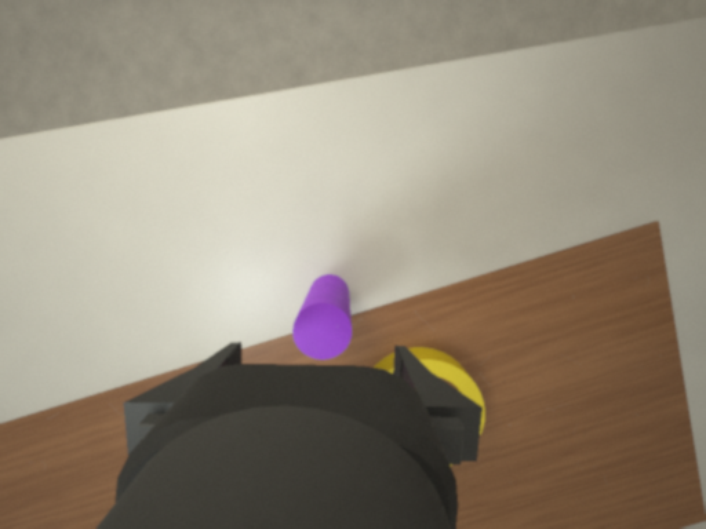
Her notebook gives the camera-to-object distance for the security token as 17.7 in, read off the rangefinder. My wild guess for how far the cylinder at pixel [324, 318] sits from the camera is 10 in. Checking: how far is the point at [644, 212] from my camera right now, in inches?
10.6 in
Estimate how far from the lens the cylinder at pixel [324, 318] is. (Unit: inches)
7.3 in
